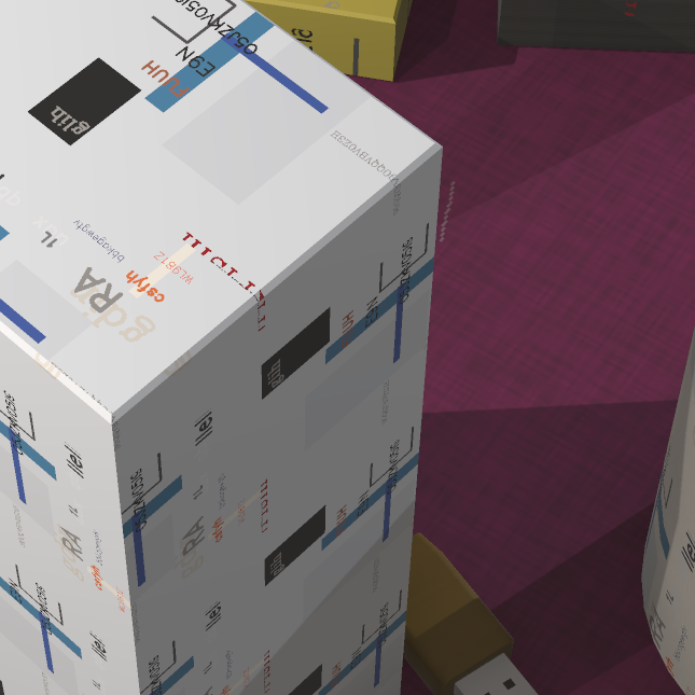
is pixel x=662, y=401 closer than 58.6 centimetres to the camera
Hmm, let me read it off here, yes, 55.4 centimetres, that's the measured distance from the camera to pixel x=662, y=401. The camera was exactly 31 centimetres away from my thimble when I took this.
Yes
